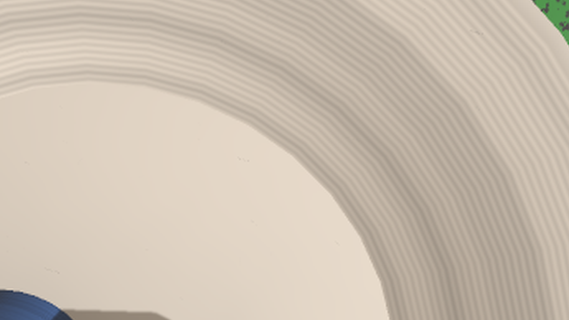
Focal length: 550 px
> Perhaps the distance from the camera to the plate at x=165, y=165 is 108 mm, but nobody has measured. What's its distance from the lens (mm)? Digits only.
124
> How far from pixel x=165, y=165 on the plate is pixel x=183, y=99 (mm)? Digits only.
16
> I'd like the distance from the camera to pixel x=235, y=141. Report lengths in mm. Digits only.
125
